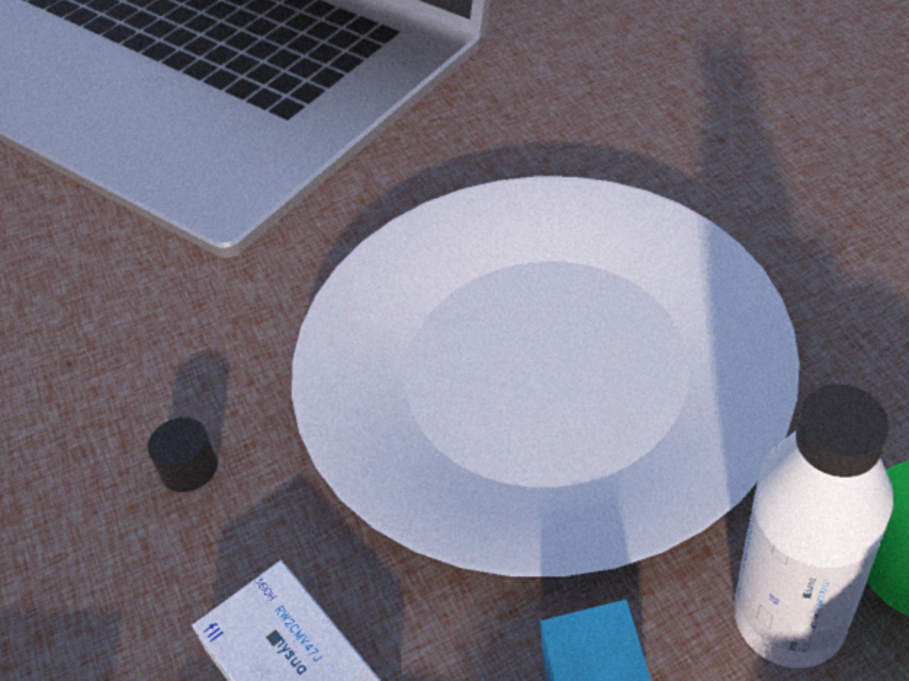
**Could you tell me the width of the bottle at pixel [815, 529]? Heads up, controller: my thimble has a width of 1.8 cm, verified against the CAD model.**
I'd say 4.6 cm.

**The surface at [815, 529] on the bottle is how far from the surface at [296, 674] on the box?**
Looks like 21.1 cm.

